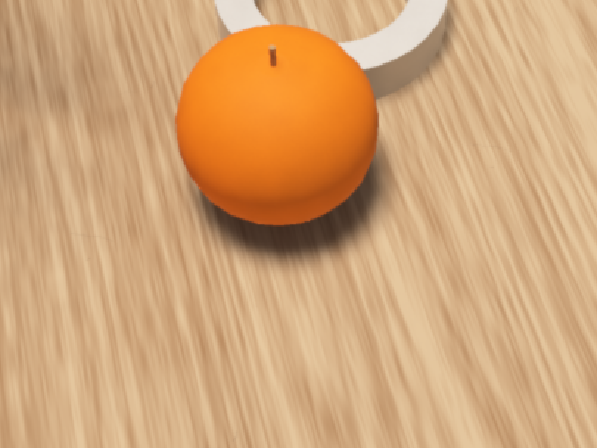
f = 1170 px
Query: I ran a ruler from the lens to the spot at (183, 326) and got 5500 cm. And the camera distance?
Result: 5500 cm can't be right. It looks like about 48 cm.
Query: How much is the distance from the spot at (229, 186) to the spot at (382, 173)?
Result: About 8.7 cm.
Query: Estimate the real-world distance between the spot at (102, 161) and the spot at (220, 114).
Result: About 9.5 cm.
